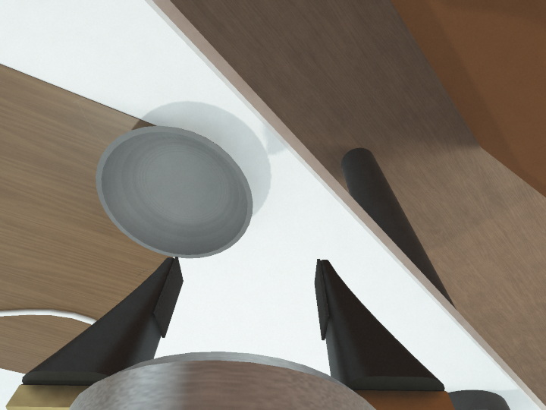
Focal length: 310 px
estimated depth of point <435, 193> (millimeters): 886
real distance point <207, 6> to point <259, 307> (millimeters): 658
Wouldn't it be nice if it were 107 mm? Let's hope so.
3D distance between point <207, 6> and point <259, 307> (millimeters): 658
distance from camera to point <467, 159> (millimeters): 825
